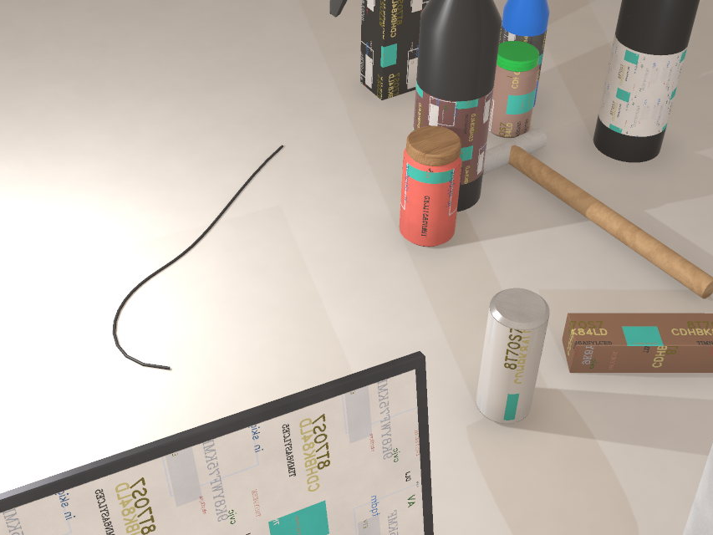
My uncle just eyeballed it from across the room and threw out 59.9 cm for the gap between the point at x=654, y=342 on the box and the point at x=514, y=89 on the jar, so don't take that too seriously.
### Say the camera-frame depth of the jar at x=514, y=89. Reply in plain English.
Measured from the camera, the jar at x=514, y=89 is 125.5 cm away.

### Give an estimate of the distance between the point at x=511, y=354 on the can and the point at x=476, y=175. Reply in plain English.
The Euclidean distance from the point at x=511, y=354 on the can to the point at x=476, y=175 measures 34.8 cm.

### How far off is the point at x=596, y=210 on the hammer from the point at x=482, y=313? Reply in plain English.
Measured in 3D, the distance from the point at x=596, y=210 on the hammer to the point at x=482, y=313 is 21.4 cm.

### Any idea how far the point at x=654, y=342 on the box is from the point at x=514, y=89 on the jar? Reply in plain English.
Taking depth into account, the point at x=654, y=342 on the box and the point at x=514, y=89 on the jar are 42.4 cm apart.

